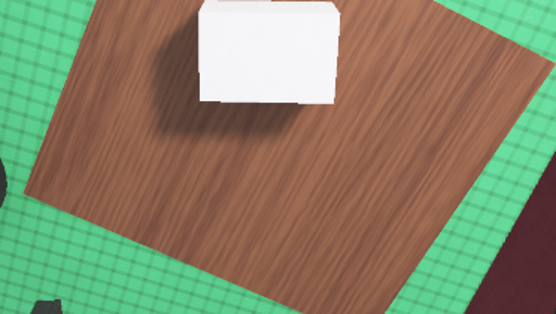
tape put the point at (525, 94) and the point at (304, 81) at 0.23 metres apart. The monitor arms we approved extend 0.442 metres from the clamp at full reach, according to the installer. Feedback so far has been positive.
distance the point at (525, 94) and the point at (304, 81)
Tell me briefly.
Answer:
Measured point to point, the point at (525, 94) and the point at (304, 81) are 0.23 metres apart.
